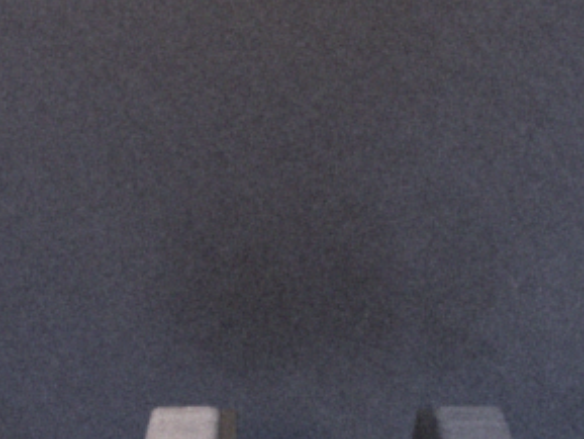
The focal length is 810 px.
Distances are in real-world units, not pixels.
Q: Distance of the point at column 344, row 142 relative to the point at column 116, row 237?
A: around 3.4cm
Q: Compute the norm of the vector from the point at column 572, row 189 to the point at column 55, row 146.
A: around 6.9cm
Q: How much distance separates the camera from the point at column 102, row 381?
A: around 12.4cm
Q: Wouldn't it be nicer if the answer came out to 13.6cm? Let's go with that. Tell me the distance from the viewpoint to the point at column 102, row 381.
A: around 12.4cm
